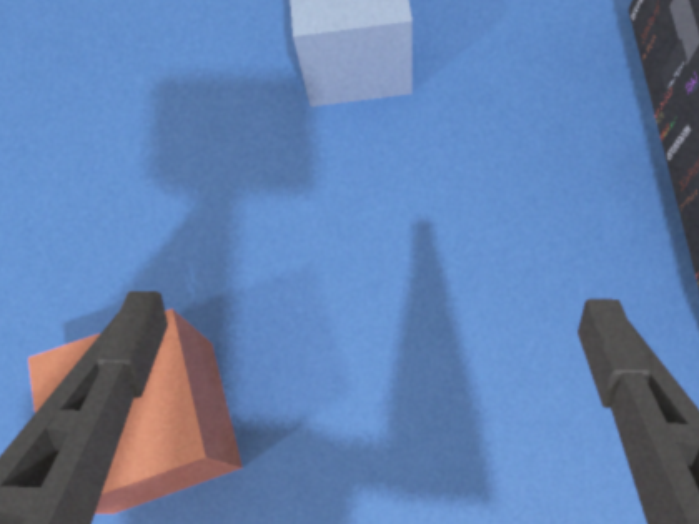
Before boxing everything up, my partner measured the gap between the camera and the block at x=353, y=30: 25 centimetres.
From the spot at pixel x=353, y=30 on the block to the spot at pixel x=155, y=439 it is 16 centimetres.
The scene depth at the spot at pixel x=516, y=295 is 26 centimetres.
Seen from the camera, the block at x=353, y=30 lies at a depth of 25 centimetres.
